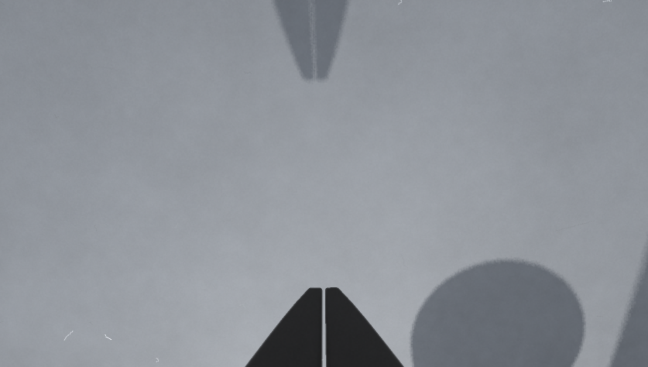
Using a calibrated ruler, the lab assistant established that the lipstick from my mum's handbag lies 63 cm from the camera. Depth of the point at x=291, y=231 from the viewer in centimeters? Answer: 18.7 cm
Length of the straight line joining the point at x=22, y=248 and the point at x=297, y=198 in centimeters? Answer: 14 cm
